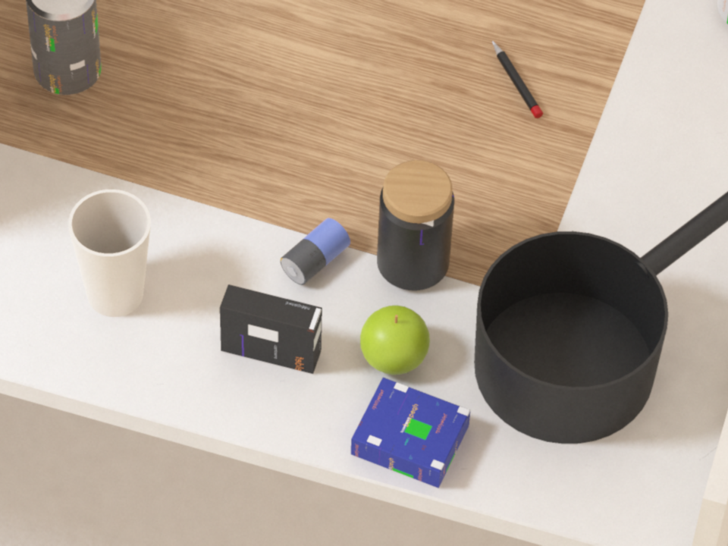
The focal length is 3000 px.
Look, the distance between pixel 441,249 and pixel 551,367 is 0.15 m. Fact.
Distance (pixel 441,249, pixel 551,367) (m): 0.15
